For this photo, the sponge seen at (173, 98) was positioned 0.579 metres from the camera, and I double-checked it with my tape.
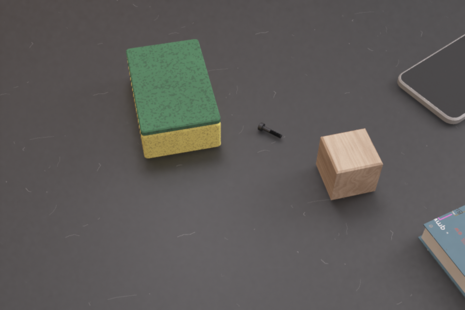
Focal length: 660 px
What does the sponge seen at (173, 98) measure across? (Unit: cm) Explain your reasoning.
Distance from the camera ≈ 57.9 cm (your figure)
Endpoints: (135, 104), (212, 90)
Size in the image = √((212 − 135)² + (104 − 90)²) = 78 px
Real size = distance from the camera × size in the image ÷ focal length = 57.9 × 78 ÷ 660 = 6.8 cm
